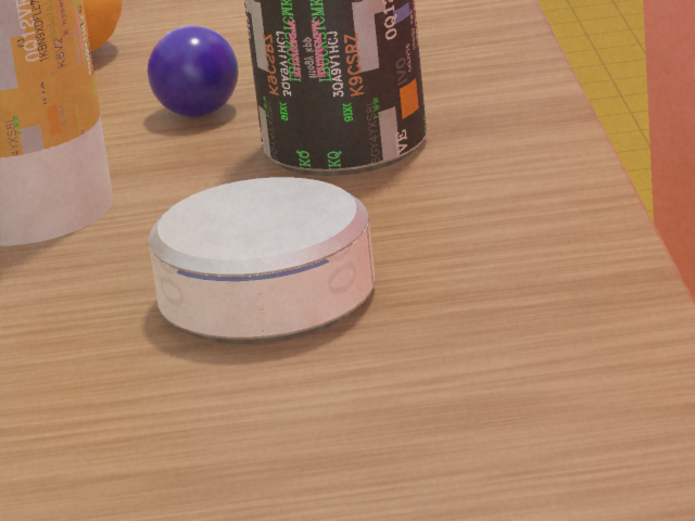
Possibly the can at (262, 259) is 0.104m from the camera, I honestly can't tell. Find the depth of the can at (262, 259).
0.851m.

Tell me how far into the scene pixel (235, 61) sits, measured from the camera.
1.078m.

